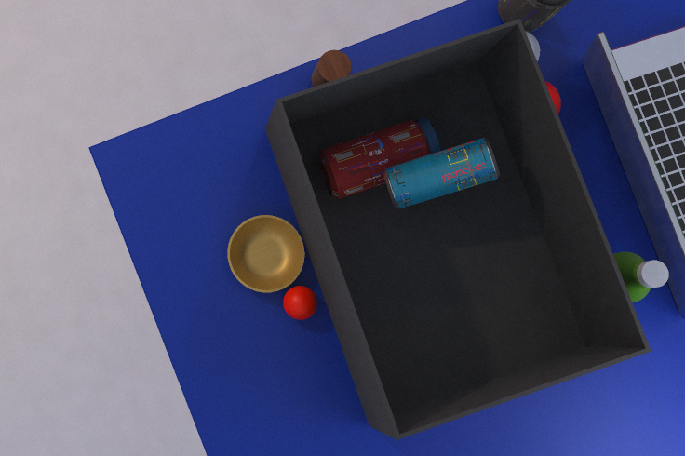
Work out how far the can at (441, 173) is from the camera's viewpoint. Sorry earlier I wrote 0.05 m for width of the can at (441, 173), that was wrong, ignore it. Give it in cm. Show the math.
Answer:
Real size ≈ 5.2 cm
Opposite edges: (435, 152), (447, 193)
Apparent size = √((447 − 435)² + (193 − 152)²) = 43 px
Focal length ≈ 1290 px
Depth = focal length × real size / apparent size = 1290 × 5.2 / 43 = 156.0 cm
